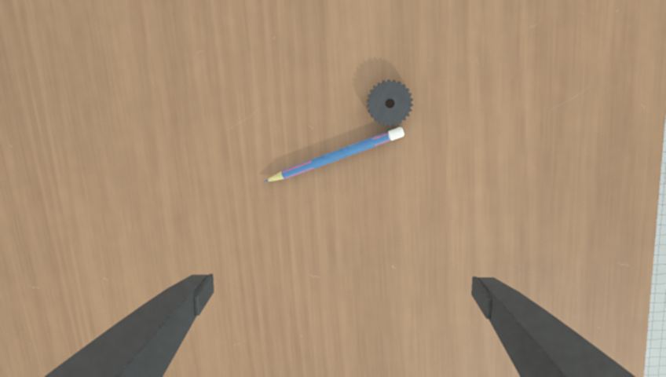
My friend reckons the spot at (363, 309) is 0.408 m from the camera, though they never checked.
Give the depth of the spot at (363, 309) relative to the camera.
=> 0.381 m.
